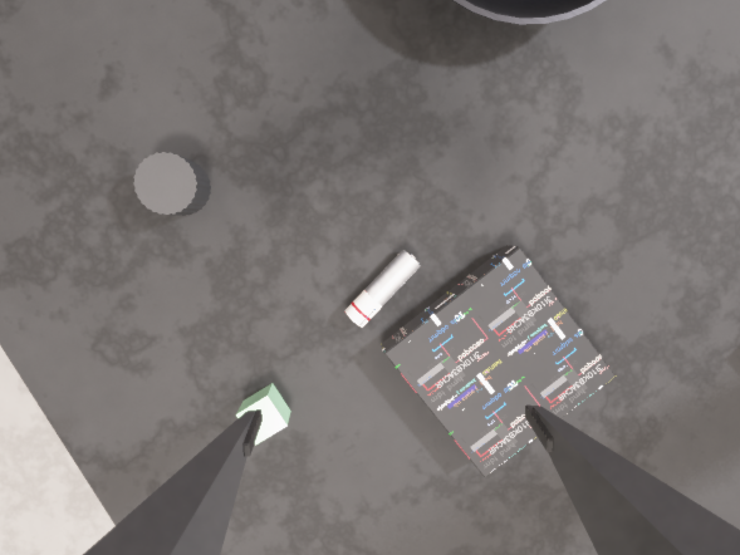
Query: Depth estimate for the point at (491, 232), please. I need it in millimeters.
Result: About 280 mm.
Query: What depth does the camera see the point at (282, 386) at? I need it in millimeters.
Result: About 282 mm.
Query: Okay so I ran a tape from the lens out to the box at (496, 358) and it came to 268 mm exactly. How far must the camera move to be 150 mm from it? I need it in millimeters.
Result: 118 mm.
